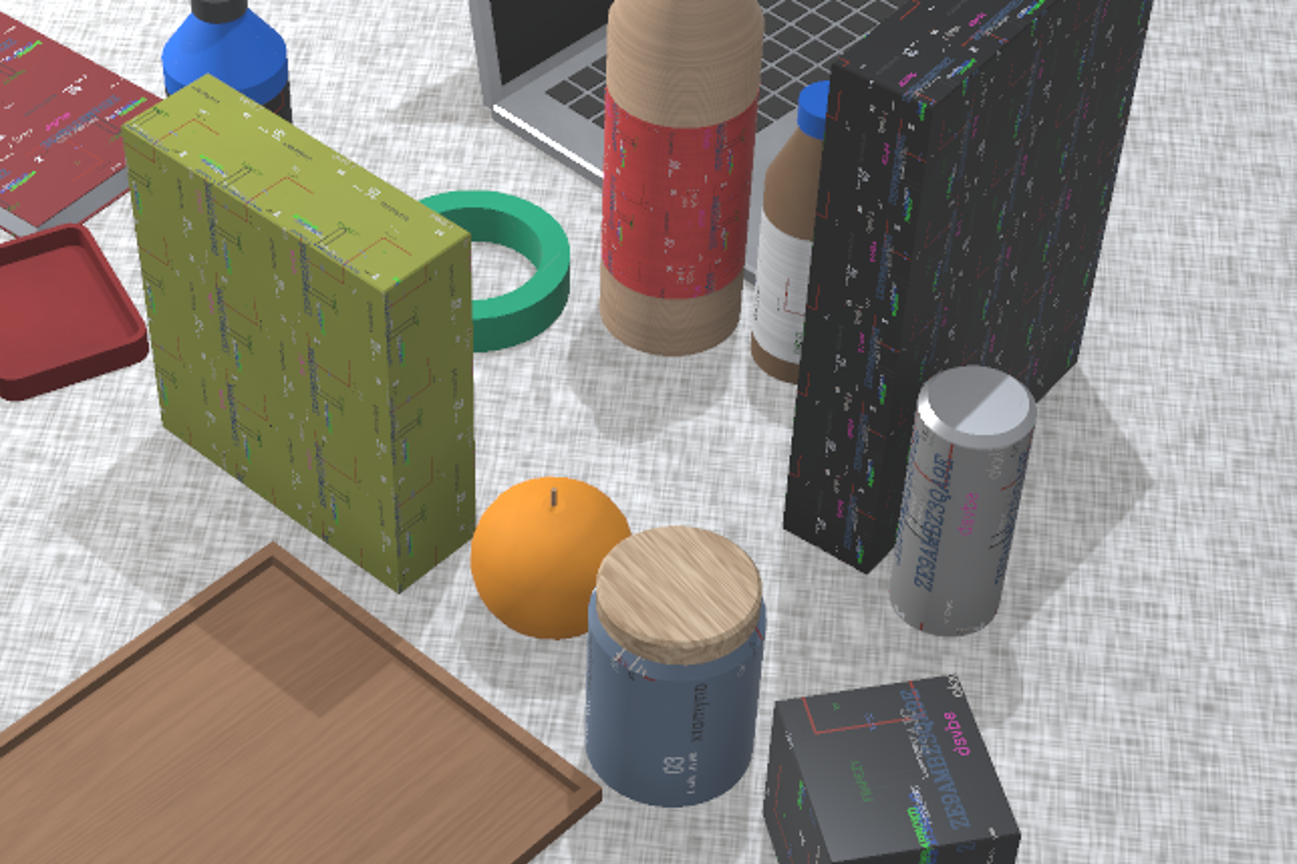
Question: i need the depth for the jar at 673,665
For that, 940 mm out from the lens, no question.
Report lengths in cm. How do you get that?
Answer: Distance from the camera: about 94.0 cm (as stated)
Answer: 94.0 cm
